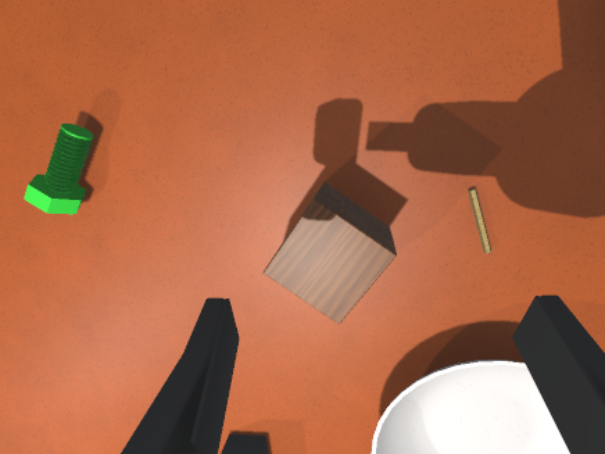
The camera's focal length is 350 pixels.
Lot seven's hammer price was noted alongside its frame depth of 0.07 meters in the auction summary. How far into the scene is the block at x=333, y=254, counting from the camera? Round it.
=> 0.19 meters
